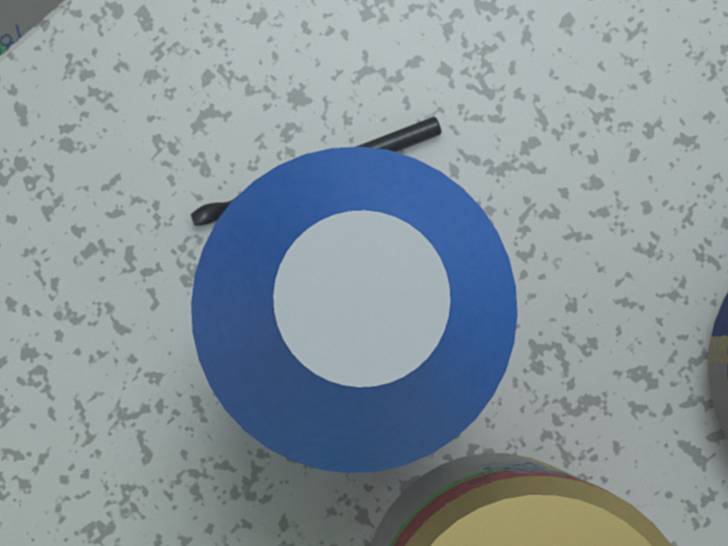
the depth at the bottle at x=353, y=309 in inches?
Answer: approximately 12.2 inches
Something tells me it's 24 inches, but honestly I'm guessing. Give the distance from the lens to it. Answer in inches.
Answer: approximately 12.2 inches
